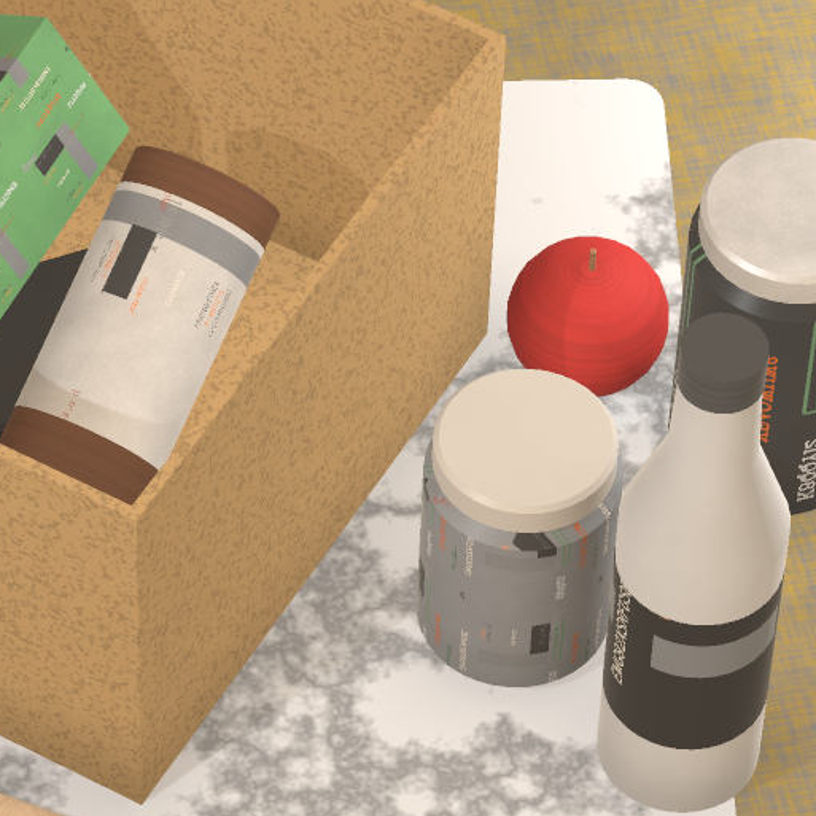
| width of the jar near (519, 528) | 7 cm |
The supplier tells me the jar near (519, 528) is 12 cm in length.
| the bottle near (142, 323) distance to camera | 198 cm |
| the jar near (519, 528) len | 12 cm |
